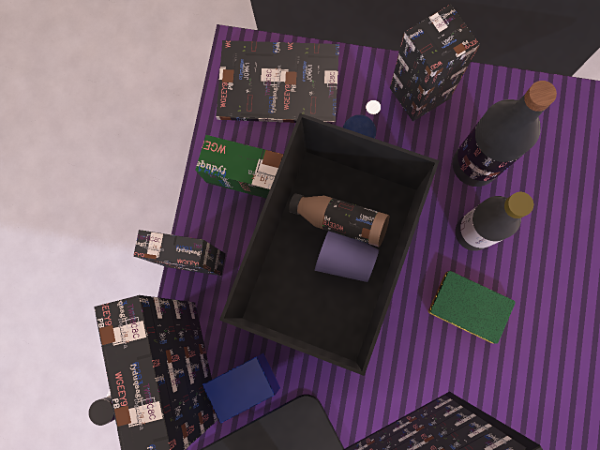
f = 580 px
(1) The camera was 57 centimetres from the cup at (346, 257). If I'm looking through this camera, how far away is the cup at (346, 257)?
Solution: 57 centimetres
